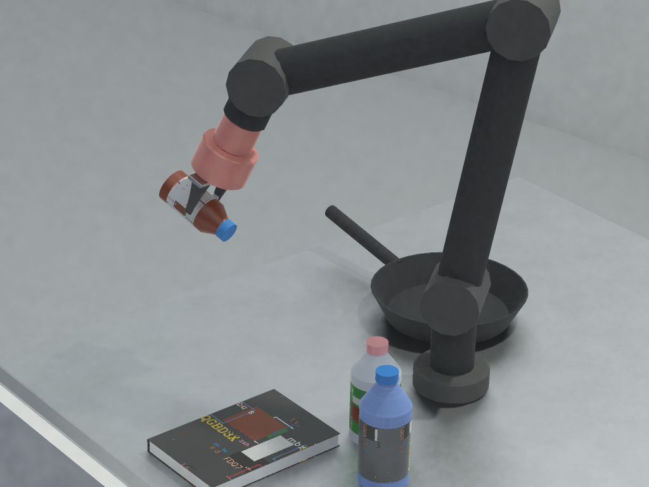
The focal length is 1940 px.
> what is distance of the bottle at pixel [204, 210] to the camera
The depth is 2.73 m.
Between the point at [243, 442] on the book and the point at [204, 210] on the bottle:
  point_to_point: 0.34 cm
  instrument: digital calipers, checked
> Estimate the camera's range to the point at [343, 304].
I'd estimate 2.99 m.
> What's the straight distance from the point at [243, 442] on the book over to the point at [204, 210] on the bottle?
0.34 cm can't be right. It looks like about 0.34 m.
